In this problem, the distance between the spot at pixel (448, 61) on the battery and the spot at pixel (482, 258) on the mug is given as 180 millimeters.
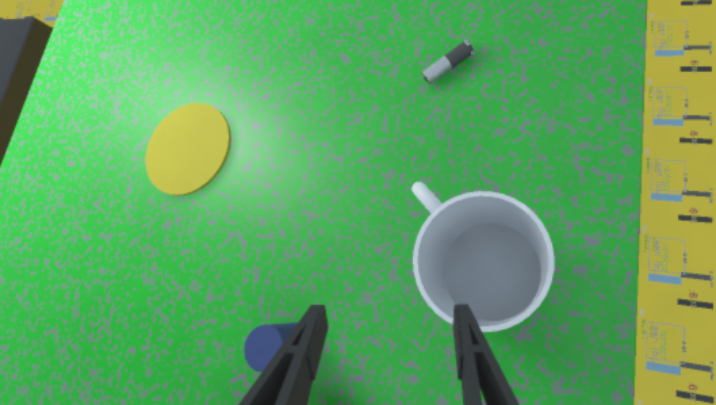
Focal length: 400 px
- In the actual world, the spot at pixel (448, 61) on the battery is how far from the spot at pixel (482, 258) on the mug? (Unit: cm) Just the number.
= 18
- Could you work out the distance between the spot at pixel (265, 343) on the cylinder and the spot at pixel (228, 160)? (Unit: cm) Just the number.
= 20.3
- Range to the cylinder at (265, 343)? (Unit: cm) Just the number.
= 32
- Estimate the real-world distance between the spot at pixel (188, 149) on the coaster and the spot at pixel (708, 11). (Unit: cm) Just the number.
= 132.1
